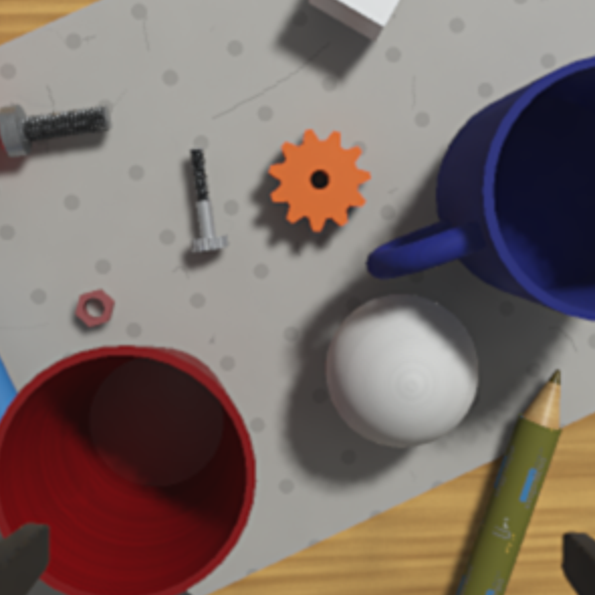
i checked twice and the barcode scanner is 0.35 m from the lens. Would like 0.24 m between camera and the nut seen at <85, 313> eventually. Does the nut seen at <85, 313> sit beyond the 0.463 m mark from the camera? no
